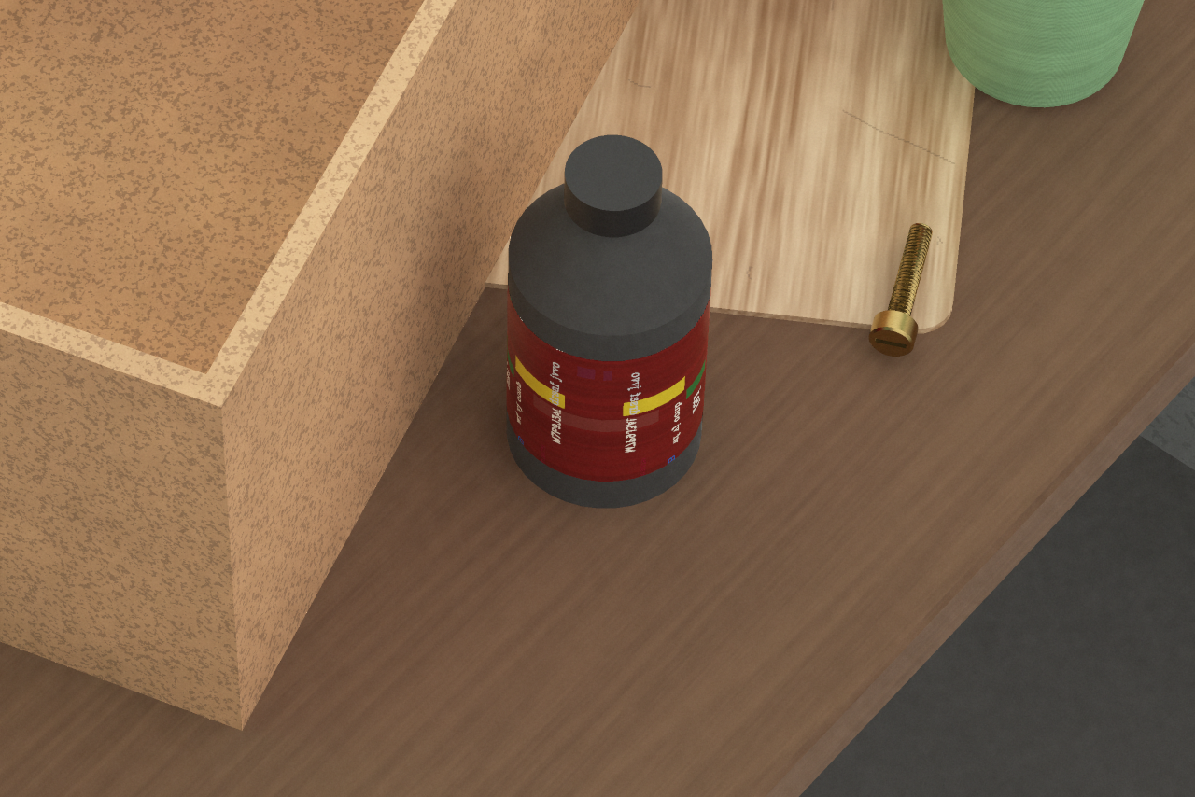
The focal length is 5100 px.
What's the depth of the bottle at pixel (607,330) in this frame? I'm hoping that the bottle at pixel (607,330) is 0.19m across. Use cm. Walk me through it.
Actual size: about 6.3 cm
Edges: (507, 320), (707, 323)
Size in pixels = sqrt((707 - 507)^2 + (323 - 320)^2) = 200 px
Depth = focal length * actual size / size in pixels = 5100 * 6.3 / 200 = 160.7 cm
